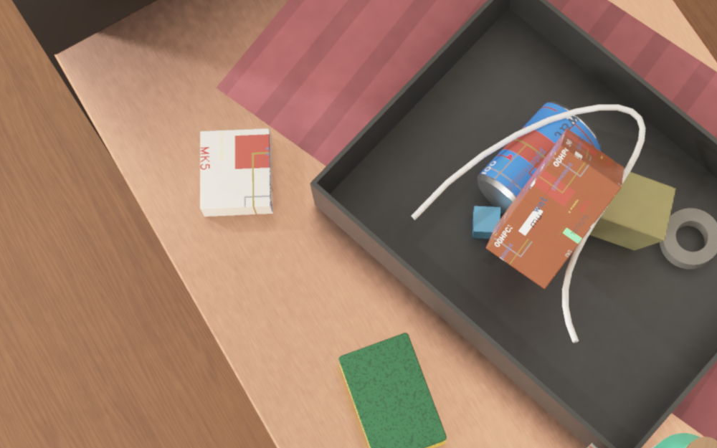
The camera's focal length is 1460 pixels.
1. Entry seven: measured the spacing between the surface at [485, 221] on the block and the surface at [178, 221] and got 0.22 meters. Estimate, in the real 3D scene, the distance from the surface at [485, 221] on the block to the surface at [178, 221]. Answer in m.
0.22 meters
